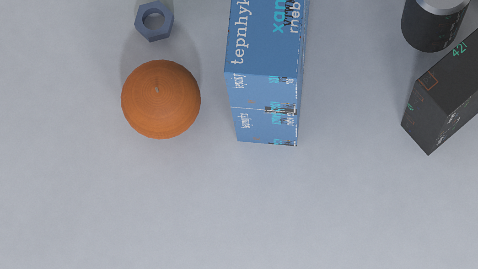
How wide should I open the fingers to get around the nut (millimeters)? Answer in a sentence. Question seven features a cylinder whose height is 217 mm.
That'd be about 36 mm.
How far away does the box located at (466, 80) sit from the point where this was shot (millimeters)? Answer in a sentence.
That's 1179 mm.
